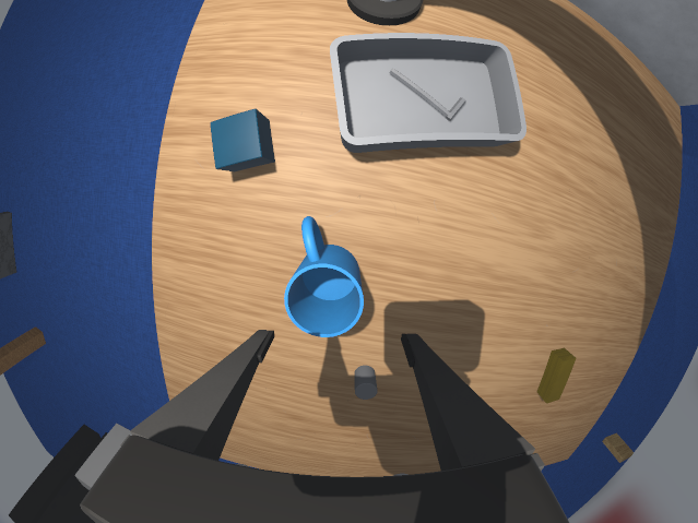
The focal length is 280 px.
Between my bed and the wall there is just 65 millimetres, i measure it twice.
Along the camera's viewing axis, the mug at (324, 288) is 309 millimetres out.
